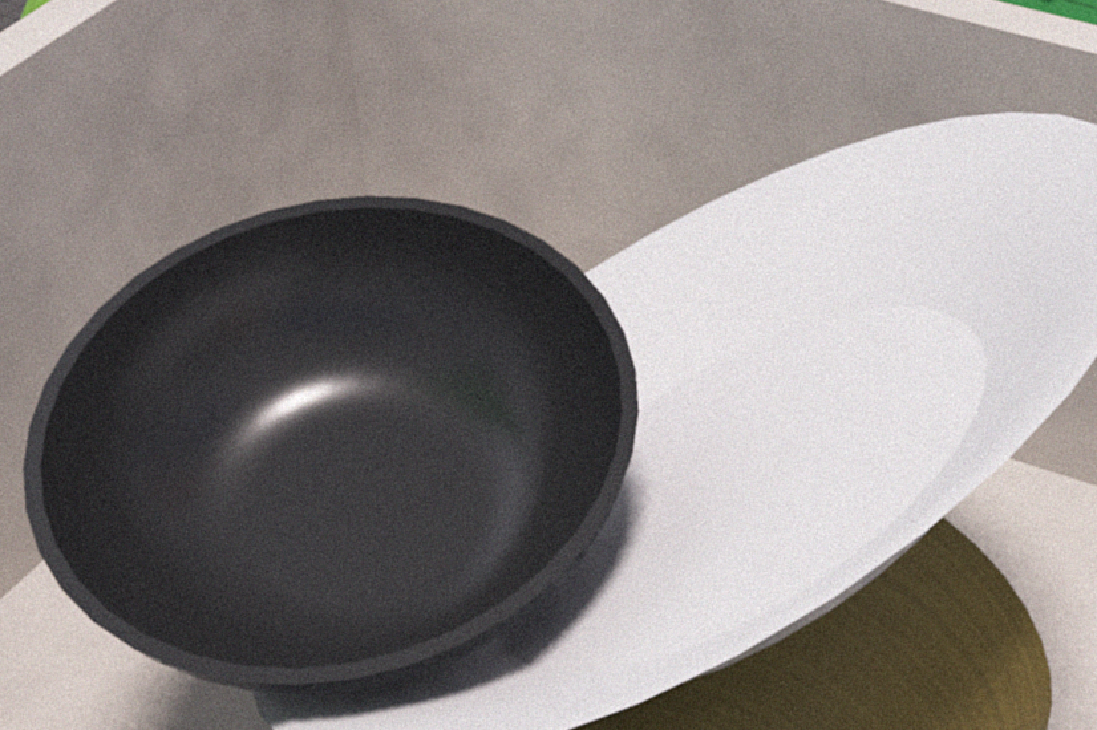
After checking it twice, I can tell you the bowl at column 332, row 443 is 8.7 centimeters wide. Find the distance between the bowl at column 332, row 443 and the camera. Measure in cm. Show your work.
Actual size = 8.7 cm (from the question)
Edges: (27, 445), (634, 445)
Size in pixels = 634 - 27 = 607 px
Focal length ≈ 2050 px
Distance from the camera = focal length · actual size / size in pixels = 2050 · 8.7 / 607 = 29.4 cm
